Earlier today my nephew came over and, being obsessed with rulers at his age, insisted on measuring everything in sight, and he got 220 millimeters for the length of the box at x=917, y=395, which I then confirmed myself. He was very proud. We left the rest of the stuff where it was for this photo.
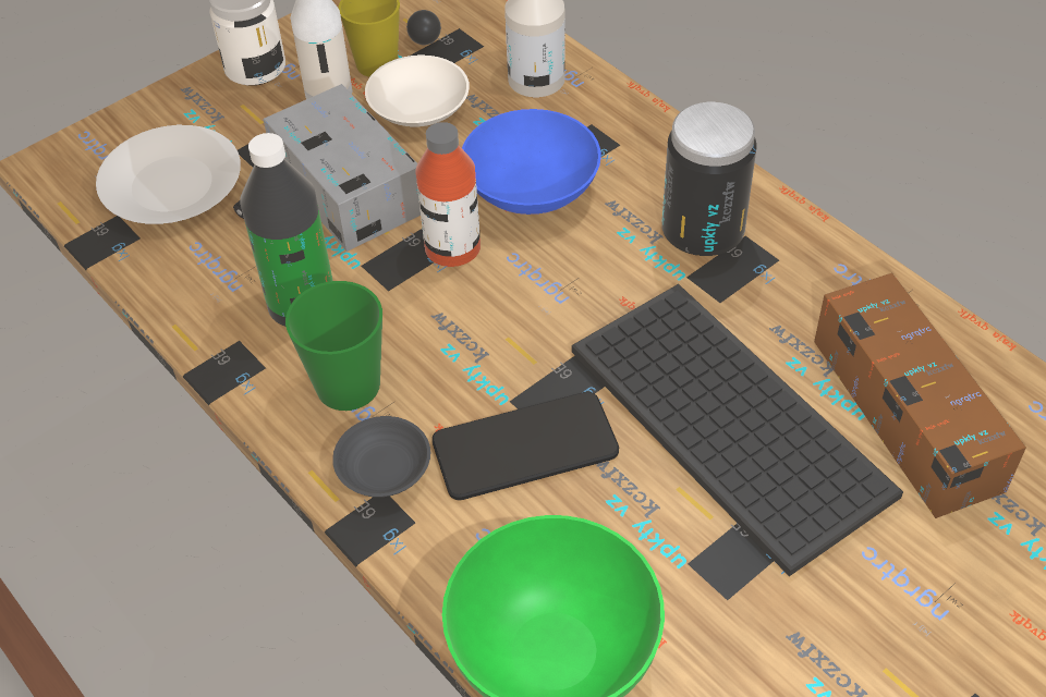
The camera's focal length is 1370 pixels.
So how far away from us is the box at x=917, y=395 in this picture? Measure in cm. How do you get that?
Real size = 22.0 cm, as given
Edges: (846, 287), (990, 497)
Size in the image = √((990 − 846)² + (497 − 287)²) = 255 px
Distance from the camera = focal length × real size / size in the image = 1370 × 22.0 / 255 = 118.2 cm
